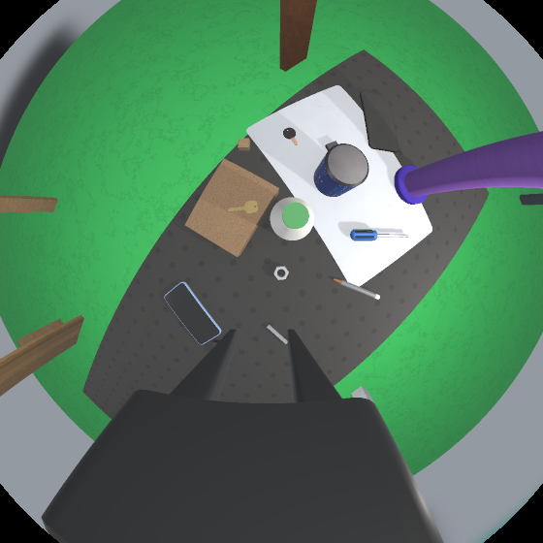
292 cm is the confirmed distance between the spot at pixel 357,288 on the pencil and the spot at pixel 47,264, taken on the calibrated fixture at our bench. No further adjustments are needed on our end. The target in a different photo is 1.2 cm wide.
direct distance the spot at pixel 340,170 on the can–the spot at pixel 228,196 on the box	21.7 cm
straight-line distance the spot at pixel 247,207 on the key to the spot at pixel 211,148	121.4 cm
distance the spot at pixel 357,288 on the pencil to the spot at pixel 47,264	292 cm
